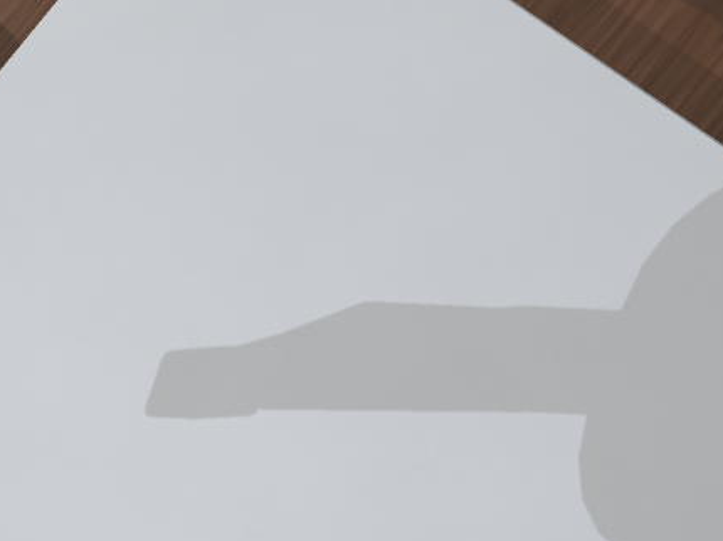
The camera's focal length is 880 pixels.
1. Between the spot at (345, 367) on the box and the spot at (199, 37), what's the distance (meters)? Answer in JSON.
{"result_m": 0.068}
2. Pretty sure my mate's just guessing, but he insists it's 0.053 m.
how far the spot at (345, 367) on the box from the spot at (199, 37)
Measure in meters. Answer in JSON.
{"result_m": 0.068}
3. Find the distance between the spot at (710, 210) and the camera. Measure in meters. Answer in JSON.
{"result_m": 0.161}
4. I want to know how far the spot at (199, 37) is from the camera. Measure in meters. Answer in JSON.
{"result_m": 0.17}
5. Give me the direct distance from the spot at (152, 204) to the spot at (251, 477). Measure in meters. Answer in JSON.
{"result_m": 0.053}
